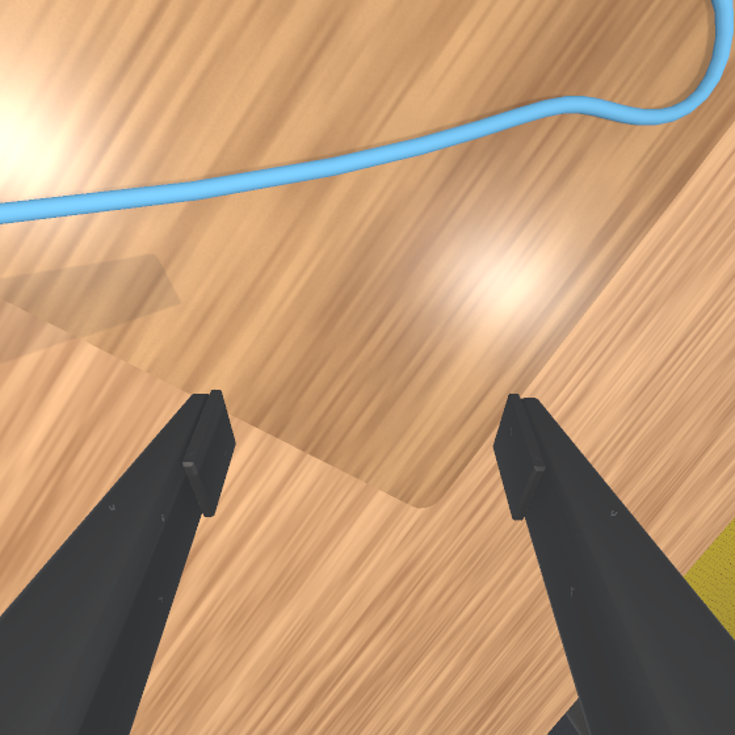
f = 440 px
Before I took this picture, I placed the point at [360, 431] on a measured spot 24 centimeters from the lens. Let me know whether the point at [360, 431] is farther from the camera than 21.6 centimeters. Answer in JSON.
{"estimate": true}
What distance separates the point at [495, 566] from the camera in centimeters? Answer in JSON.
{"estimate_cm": 30.9}
